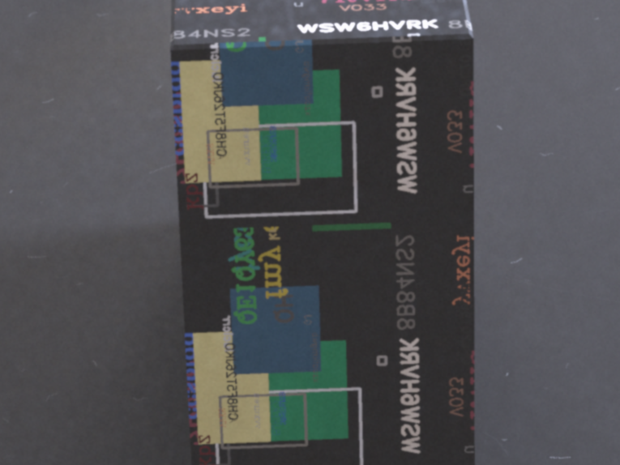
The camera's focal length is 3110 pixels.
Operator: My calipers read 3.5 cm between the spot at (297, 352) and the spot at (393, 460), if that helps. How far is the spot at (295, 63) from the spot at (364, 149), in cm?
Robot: 2.5
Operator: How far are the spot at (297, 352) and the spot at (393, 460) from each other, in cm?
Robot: 3.5
